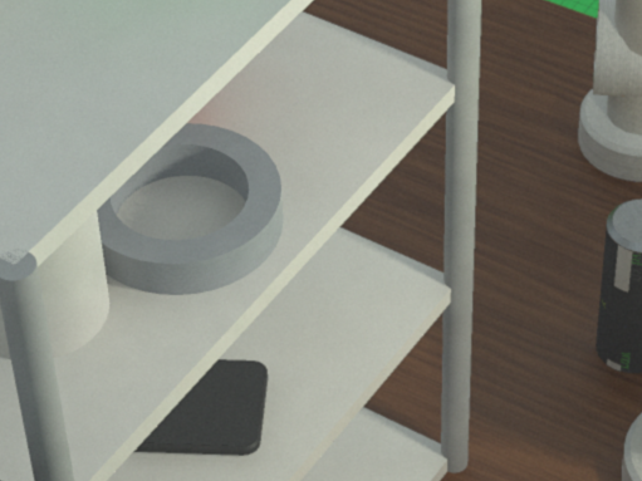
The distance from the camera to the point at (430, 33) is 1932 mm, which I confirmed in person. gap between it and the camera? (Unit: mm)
1932 mm
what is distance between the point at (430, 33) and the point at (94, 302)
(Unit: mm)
approx. 814 mm
